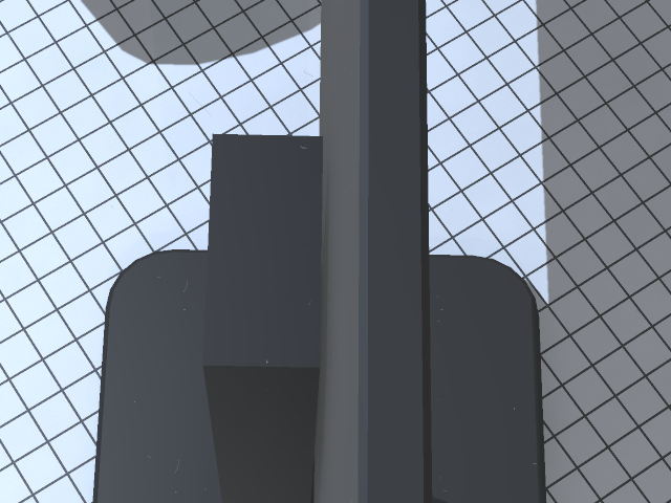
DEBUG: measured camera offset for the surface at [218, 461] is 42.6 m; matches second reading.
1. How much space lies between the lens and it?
It looks closer to 42.6 cm, so I'd double-check that 42.6 m.
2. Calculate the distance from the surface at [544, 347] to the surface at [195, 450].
About 14.4 cm, straight-line.
